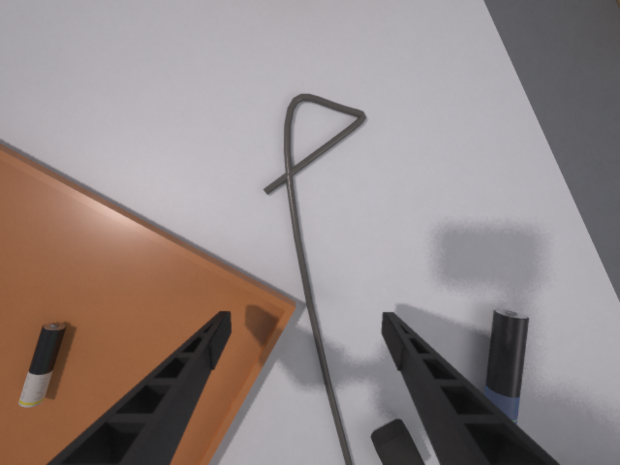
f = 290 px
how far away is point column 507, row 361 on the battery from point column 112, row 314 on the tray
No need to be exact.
23 cm
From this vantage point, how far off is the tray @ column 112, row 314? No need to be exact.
17 cm
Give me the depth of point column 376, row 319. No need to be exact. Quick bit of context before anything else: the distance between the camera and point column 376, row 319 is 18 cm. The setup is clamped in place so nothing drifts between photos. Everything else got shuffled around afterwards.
18 cm
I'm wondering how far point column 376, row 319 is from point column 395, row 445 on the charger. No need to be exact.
7 cm
